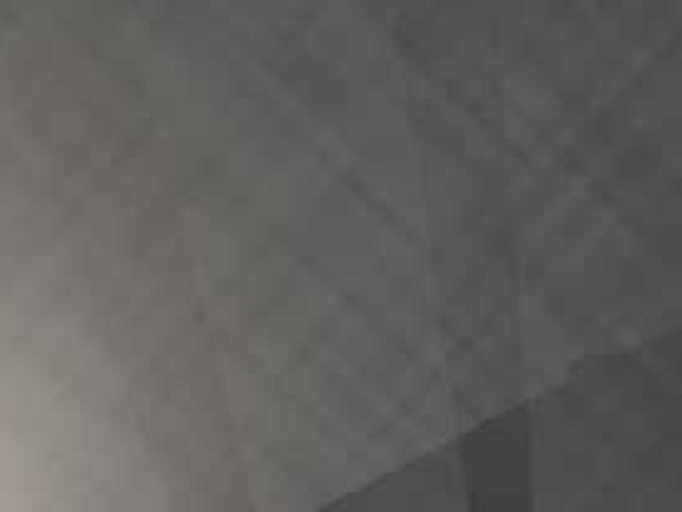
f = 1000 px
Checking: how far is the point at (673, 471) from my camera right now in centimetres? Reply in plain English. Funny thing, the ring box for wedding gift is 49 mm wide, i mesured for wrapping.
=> The camera is 13.4 centimeters from the point at (673, 471).
